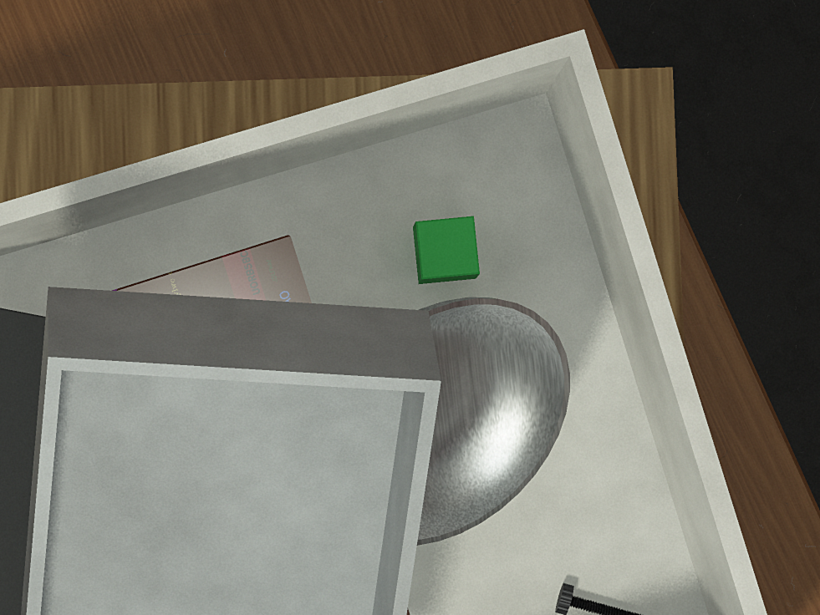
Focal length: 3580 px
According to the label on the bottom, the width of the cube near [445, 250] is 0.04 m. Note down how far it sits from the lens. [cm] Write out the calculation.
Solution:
Physical size = 4.0 cm (from the question)
Edge pixels: (416, 253), (476, 247)
Size in the image = √((476 - 416)² + (253 - 247)²) = 60 px
Distance from the camera = focal length × physical size / size in the image = 3580 × 4.0 / 60 = 238.7 cm
